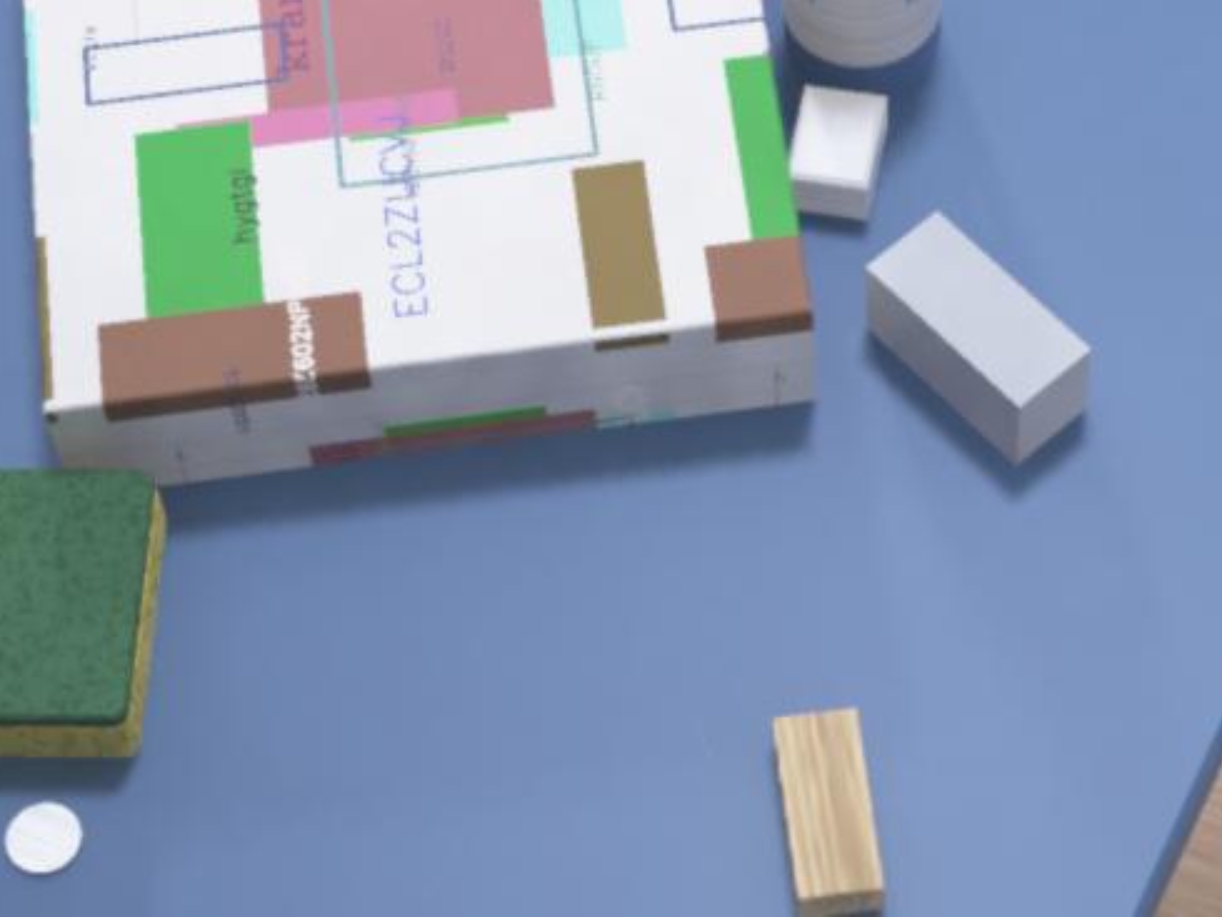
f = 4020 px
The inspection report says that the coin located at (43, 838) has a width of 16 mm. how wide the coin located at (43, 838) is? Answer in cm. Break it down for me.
Physical size ≈ 1.6 cm (from the question)
Answer: 1.6 cm
